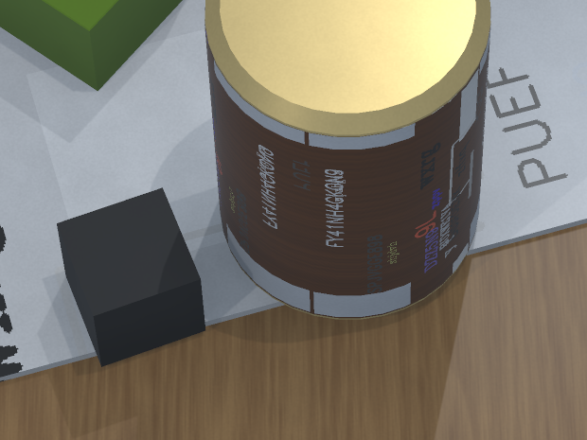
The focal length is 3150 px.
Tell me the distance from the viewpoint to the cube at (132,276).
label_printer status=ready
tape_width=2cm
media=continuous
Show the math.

Real size ≈ 3.5 cm
Opposite edges: (74, 296), (190, 256)
Size in pixels = sqrt((190 - 74)^2 + (296 - 256)^2) = 123 px
Distance from the camera = focal length * real size / size in pixels = 3150 * 3.5 / 123 = 89.6 cm
